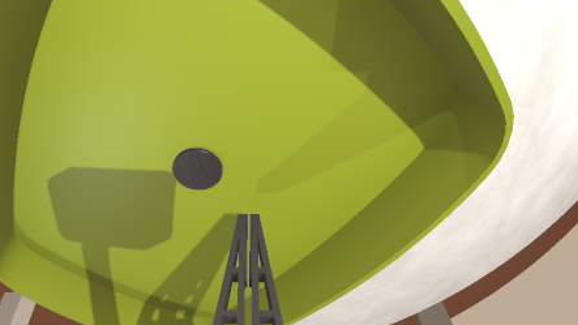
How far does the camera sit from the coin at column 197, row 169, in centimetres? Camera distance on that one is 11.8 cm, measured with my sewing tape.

11.8 cm

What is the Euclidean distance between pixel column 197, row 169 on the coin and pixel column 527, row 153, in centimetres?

Approx. 24.4 cm

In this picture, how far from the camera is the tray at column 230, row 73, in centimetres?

Approx. 9.8 cm

